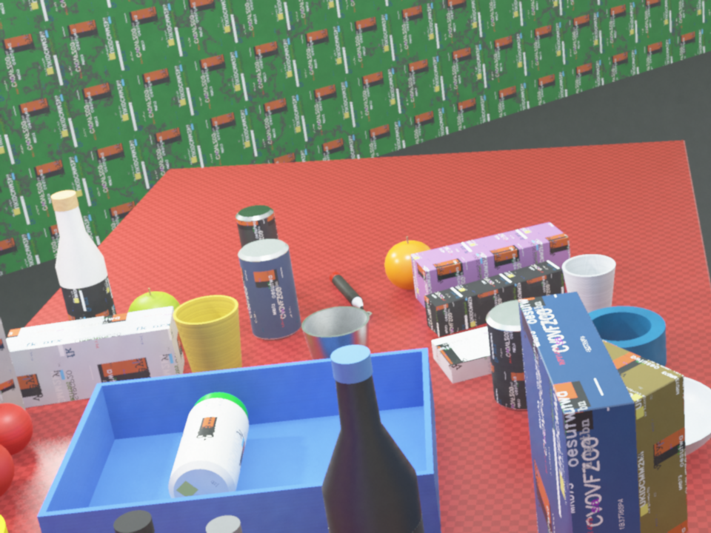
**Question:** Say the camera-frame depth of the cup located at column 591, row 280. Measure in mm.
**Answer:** About 1564 mm

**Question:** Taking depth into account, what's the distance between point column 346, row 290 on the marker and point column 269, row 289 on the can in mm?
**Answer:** About 149 mm

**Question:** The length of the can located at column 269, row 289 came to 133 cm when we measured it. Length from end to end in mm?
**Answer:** Roughly 133 mm. The 133 cm figure must have the wrong number or unit.

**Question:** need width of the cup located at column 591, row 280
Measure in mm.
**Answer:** About 61 mm

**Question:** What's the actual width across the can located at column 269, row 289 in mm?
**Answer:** About 64 mm

